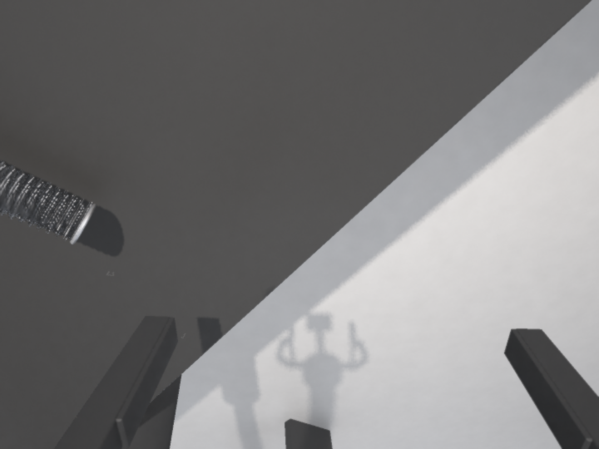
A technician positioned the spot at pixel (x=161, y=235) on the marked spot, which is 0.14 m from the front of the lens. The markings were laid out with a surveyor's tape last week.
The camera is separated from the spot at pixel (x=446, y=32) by 0.104 m.
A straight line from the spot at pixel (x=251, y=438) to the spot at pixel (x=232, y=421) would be 0.199 m long.
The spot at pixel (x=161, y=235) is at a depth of 0.14 m.
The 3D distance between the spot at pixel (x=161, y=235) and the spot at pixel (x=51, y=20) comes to 0.07 m.
